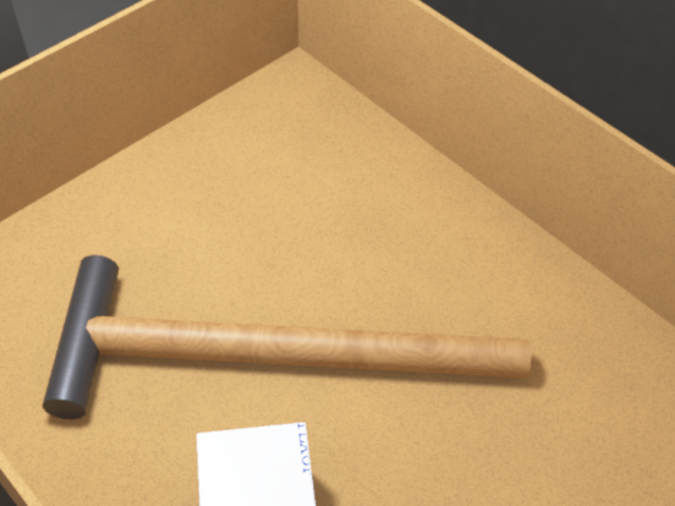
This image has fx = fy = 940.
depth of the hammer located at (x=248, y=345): 597 millimetres.
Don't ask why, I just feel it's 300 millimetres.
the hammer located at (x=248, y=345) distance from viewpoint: 597 millimetres.
